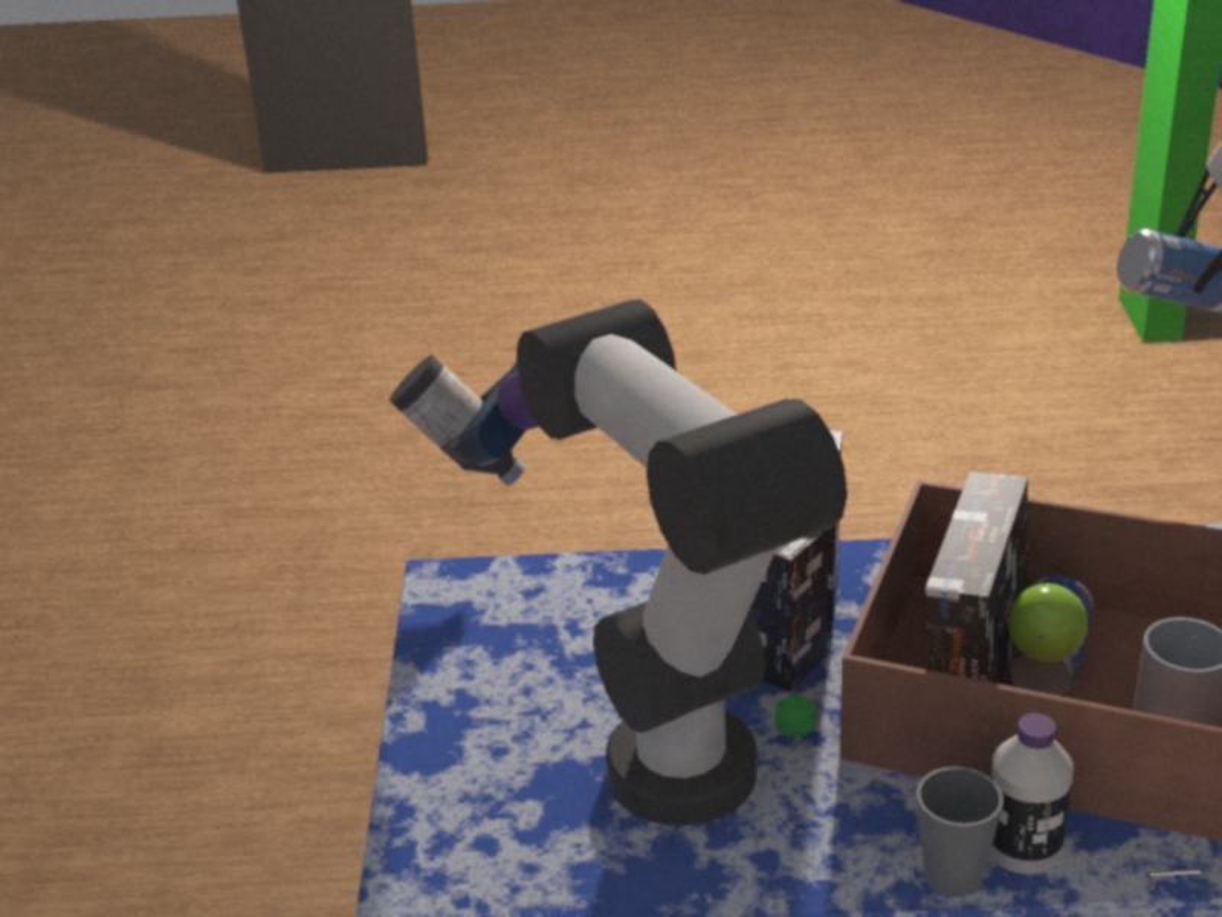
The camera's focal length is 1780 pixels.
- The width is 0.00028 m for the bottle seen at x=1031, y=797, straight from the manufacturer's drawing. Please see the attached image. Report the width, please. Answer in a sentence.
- I think there's been a mix-up: it looks like 0.06 m, not 0.00028 m.
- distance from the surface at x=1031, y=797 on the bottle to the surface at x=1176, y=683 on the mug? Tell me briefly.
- About 0.2 m apart.
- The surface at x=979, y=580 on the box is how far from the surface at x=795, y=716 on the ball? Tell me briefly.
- About 0.21 m.
